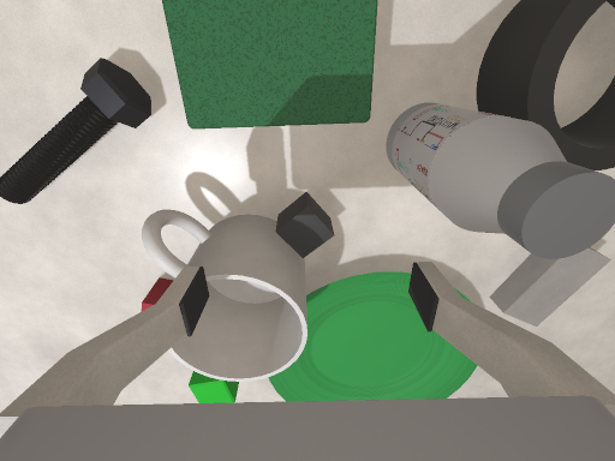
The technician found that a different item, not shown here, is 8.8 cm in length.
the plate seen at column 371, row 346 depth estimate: 29 cm.
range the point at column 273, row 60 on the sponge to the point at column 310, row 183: 8.8 cm.
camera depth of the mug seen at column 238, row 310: 24.9 cm.
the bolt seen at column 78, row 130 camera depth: 17.1 cm.
